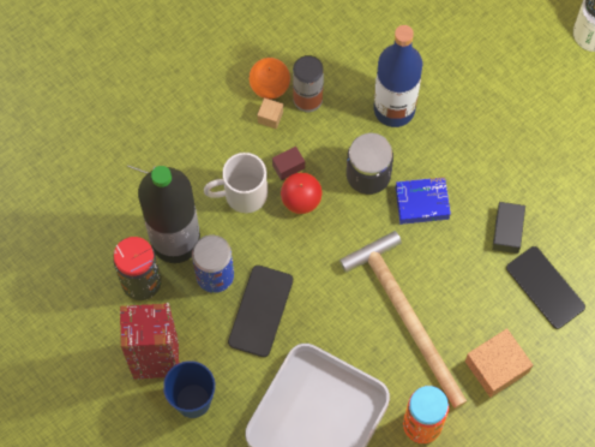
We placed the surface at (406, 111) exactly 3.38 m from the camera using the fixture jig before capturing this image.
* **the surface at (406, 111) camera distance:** 3.38 m
